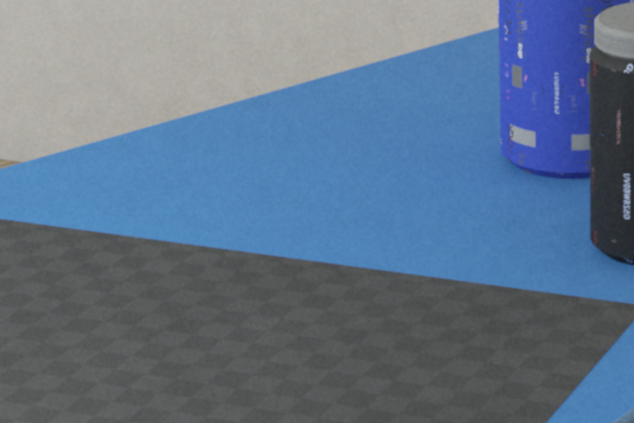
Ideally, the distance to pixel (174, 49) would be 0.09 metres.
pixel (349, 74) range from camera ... 1.76 metres
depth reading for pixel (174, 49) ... 4.09 metres
